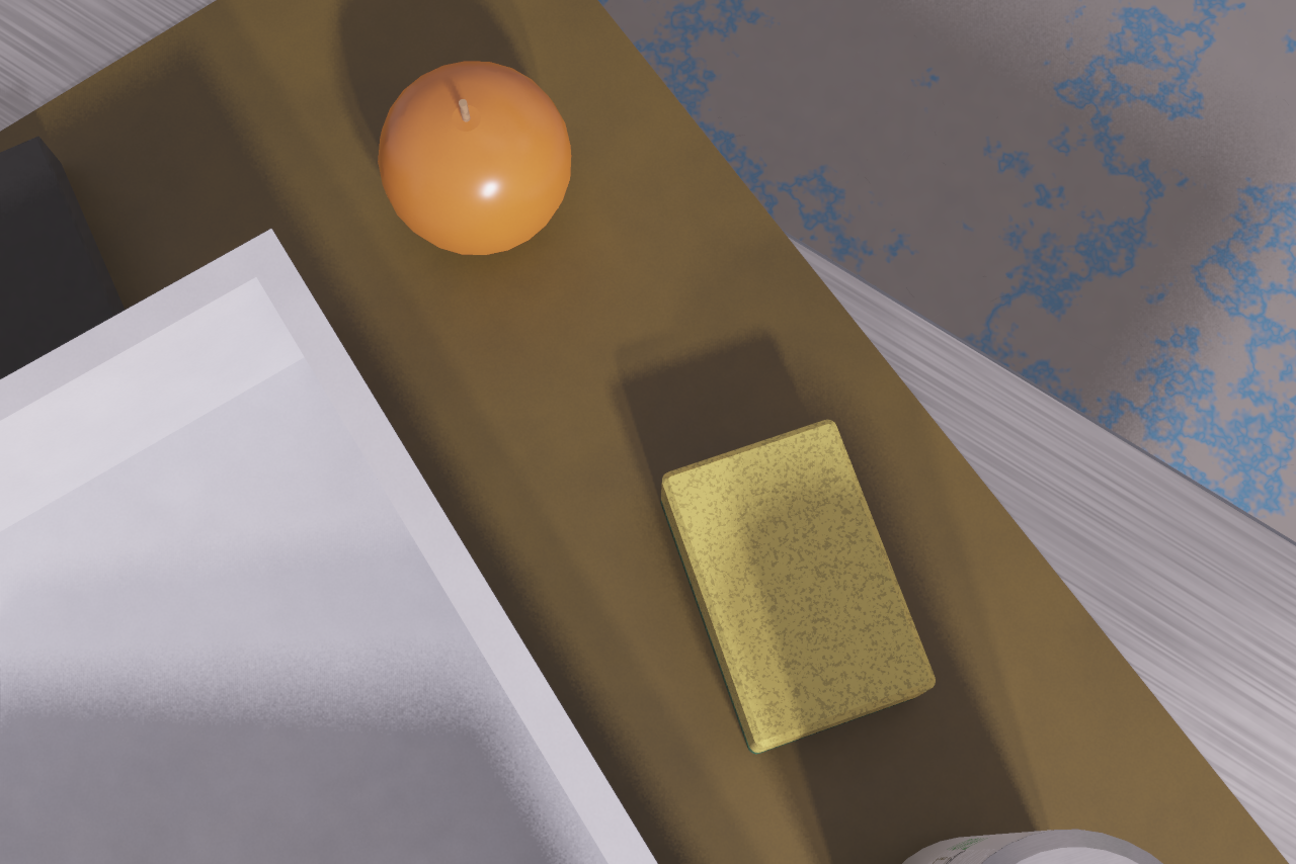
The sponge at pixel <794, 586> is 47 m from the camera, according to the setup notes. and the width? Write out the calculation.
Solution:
47 m can't be right, so I'll go by the picture.
Depth ~ 46.9 cm
Opposite edges: (702, 617), (885, 552)
Span in the image = sqrt((885 - 702)**2 + (617 - 552)**2) = 194 px
Focal length ~ 1570 px
Actual span = depth * span in the image / focal length = 46.9 * 194 / 1570 = 5.8 cm
